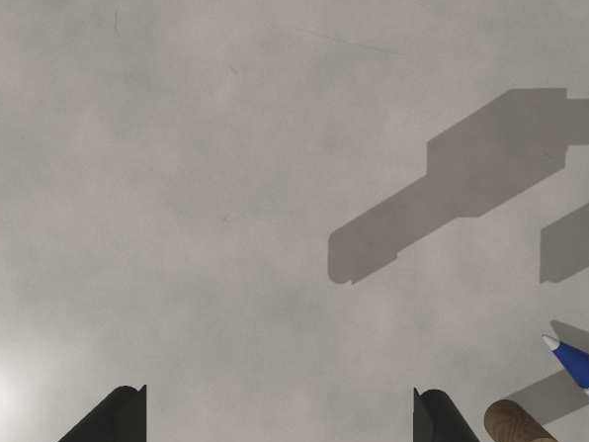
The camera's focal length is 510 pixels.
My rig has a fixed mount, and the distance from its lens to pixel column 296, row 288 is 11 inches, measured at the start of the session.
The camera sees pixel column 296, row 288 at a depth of 11 inches.
